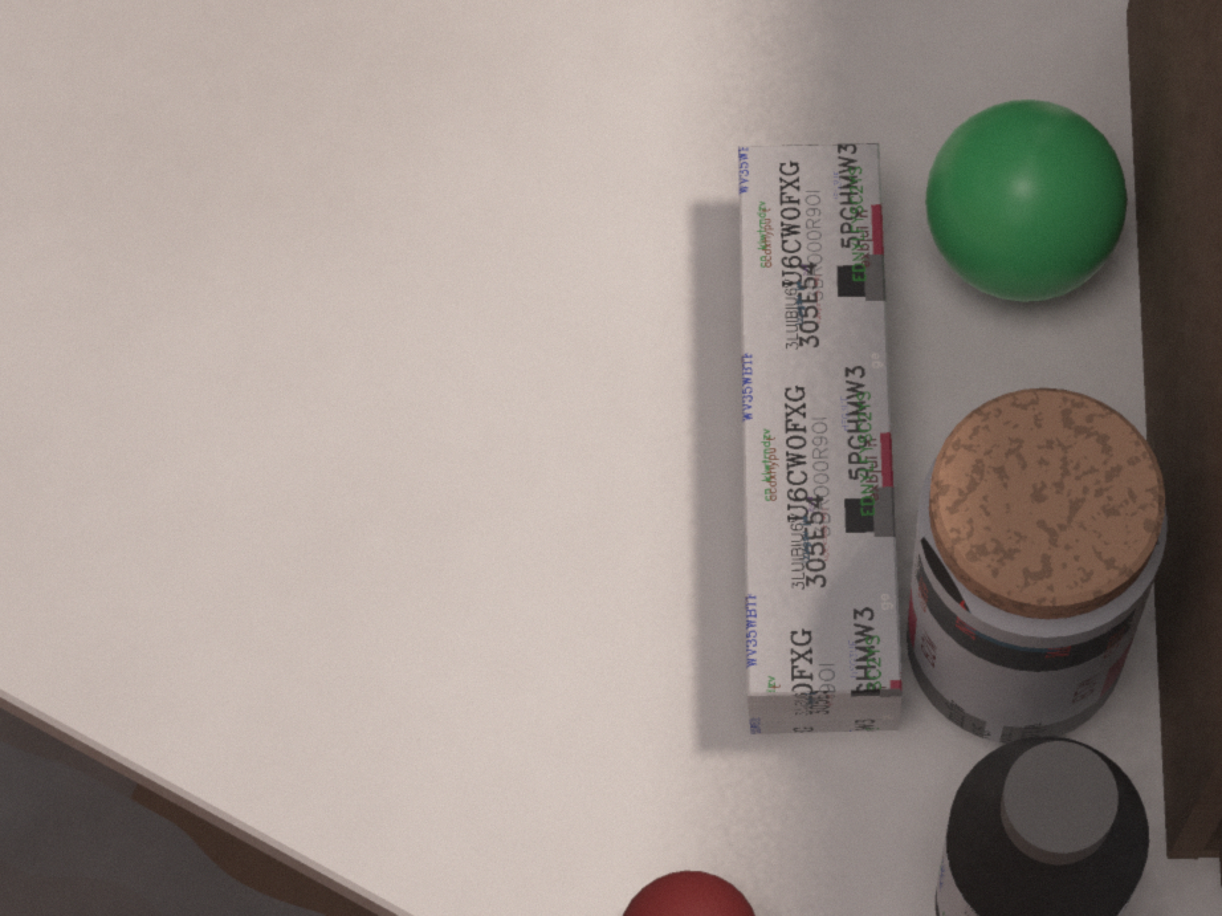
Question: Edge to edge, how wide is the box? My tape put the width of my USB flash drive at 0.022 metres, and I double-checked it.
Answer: 0.046 metres

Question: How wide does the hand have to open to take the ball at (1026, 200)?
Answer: 0.065 metres

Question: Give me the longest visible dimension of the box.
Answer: 0.194 metres

